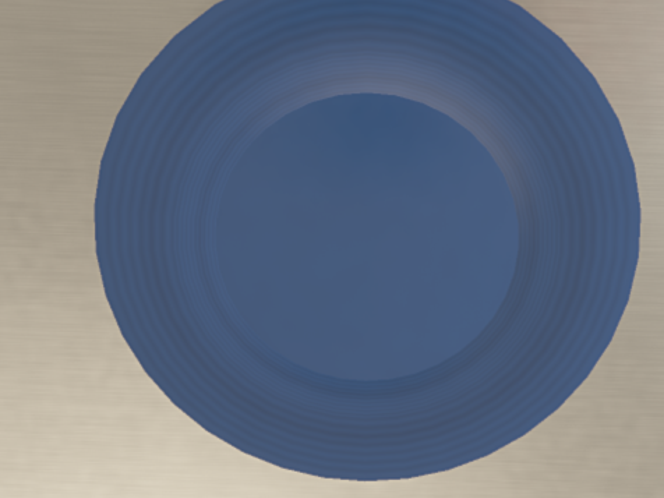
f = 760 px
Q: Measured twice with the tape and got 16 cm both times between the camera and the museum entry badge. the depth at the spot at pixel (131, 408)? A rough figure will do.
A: 37 cm
